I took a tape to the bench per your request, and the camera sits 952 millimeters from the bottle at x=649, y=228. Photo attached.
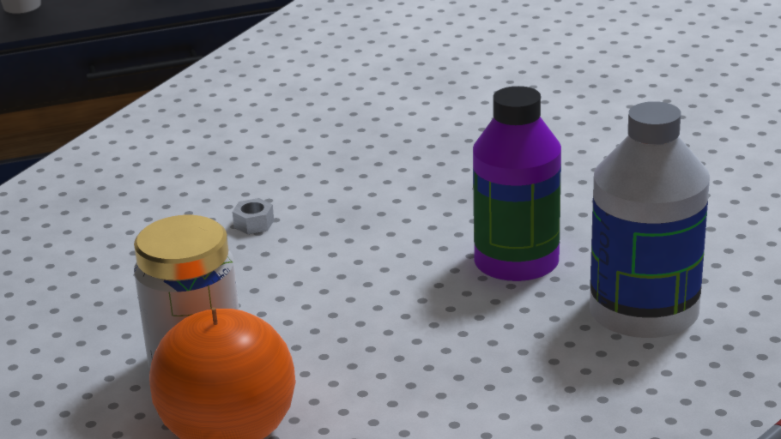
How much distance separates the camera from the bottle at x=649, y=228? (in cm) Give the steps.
Distance = 95.2 cm (from the question)
Answer: 95.2 cm
